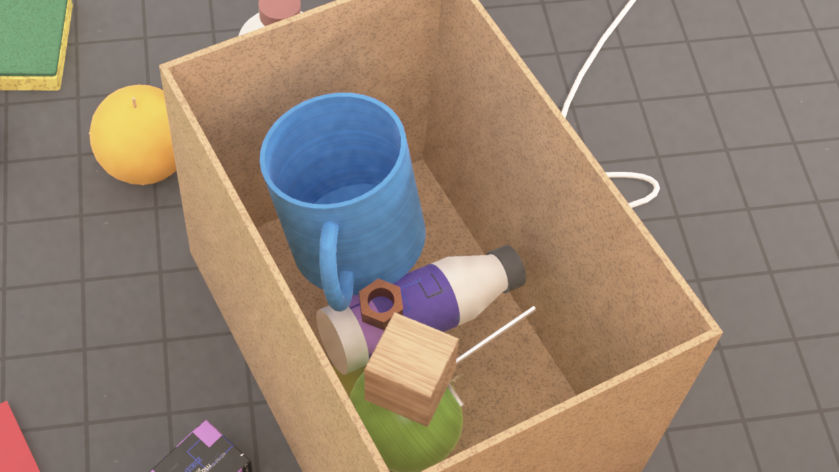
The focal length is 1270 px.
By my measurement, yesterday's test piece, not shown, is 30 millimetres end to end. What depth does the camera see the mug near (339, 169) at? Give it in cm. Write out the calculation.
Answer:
Actual size ≈ 8.6 cm
Endpoints: (280, 222), (413, 173)
Size in pixels = √((413 - 280)² + (222 - 173)²) = 142 px
Depth = focal length · actual size / size in pixels = 1270 · 8.6 / 142 = 76.9 cm
